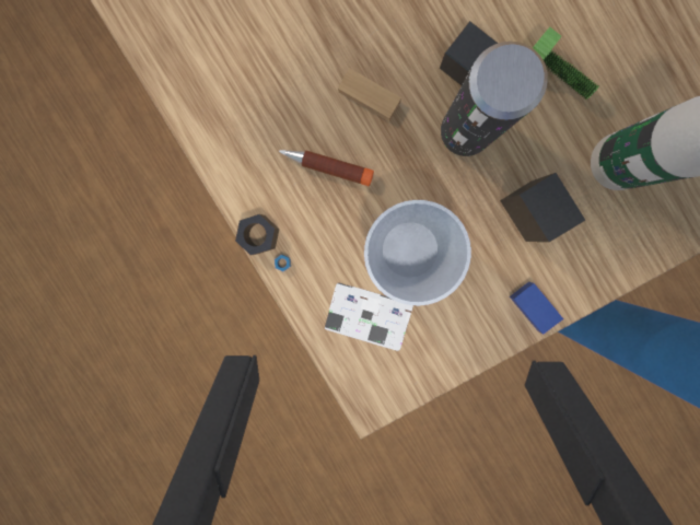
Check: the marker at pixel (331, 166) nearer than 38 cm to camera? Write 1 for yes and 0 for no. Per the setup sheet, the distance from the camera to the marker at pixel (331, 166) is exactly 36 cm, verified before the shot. 1.
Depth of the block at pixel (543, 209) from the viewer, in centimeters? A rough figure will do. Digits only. 31
